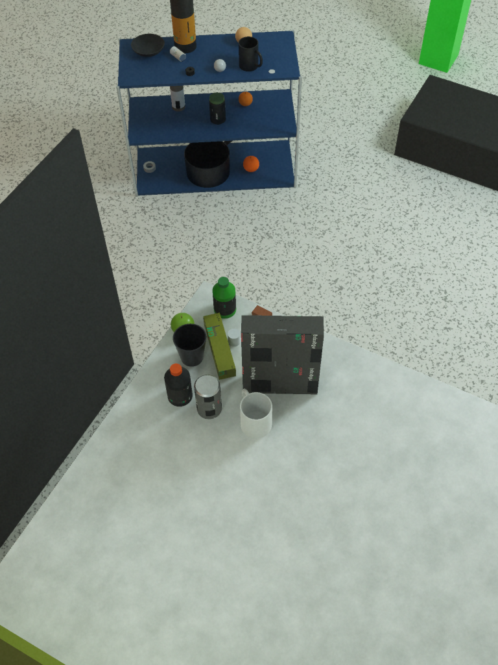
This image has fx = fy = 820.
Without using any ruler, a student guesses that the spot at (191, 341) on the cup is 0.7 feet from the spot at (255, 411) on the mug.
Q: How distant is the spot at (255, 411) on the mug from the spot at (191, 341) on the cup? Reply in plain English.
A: ~0.9 feet
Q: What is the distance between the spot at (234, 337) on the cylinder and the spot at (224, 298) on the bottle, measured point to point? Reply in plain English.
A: ~0.4 feet
